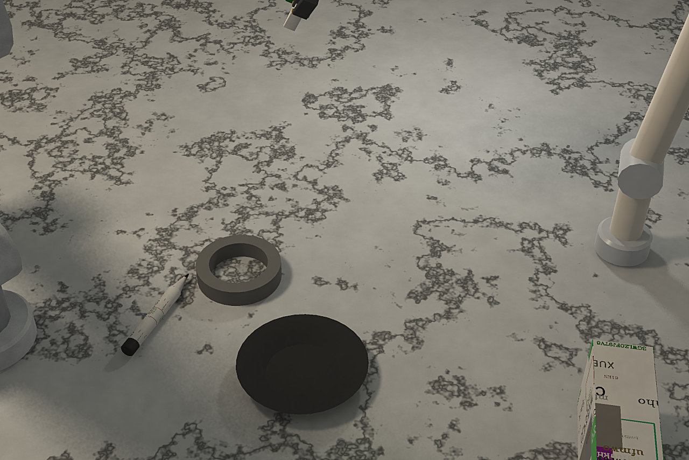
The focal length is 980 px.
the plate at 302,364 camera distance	1.159 m.
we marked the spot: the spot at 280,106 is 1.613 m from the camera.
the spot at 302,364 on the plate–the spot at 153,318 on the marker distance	0.199 m.
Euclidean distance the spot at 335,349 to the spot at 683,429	0.413 m.
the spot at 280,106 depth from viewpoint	1.613 m.
